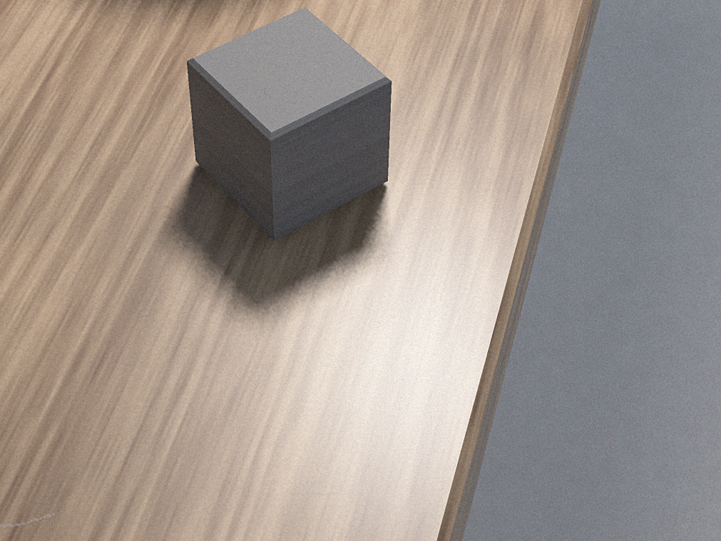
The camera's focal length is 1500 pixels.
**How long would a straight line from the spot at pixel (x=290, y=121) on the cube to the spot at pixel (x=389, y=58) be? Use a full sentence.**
The straight-line distance between the spot at pixel (x=290, y=121) on the cube and the spot at pixel (x=389, y=58) is 61 millimeters.

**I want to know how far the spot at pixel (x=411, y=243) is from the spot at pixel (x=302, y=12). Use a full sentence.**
The segment joining the spot at pixel (x=411, y=243) and the spot at pixel (x=302, y=12) has a length of 50 millimeters.

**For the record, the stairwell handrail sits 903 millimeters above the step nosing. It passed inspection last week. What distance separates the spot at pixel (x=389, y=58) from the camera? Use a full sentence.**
The range from the camera to the spot at pixel (x=389, y=58) is 324 millimeters.

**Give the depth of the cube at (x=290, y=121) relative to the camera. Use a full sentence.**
The distance between the lens and the cube at (x=290, y=121) is 269 millimeters.

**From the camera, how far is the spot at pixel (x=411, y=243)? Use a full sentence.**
The distance between the lens and the spot at pixel (x=411, y=243) is 287 millimeters.

